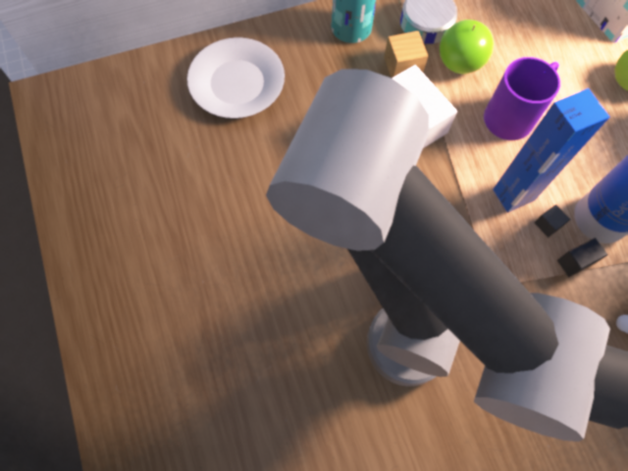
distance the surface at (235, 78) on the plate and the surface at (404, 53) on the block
Approximately 0.256 meters.
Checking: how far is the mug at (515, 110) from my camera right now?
0.762 meters.
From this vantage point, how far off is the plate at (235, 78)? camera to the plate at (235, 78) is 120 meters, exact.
That 120 meters doesn't fit this picture. I'd estimate 0.857 meters.
